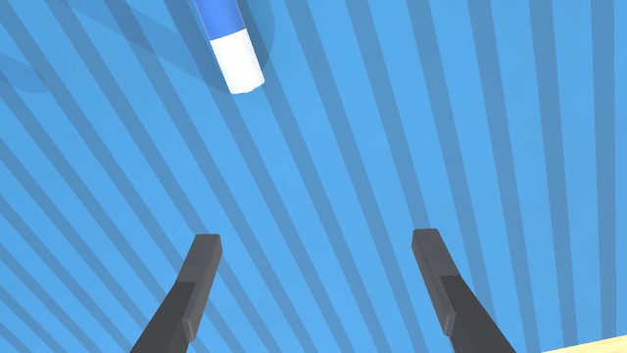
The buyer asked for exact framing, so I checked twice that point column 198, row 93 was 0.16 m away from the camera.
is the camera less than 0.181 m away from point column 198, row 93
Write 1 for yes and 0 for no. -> 1
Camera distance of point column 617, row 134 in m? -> 0.165
